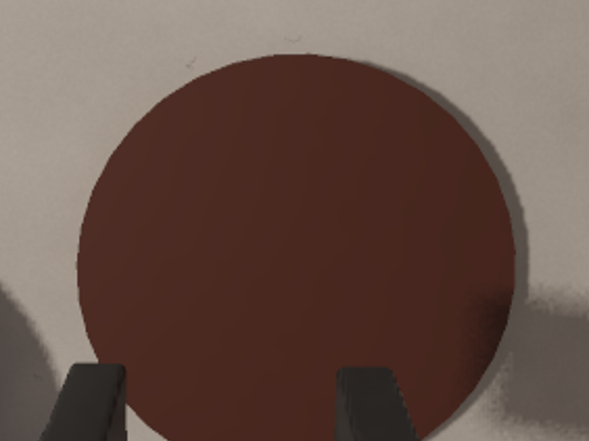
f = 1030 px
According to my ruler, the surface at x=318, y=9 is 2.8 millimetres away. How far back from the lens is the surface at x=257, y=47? ~196 millimetres
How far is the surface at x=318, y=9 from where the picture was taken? I think there's been a mix-up: it looks like 195 millimetres, not 2.8 millimetres.
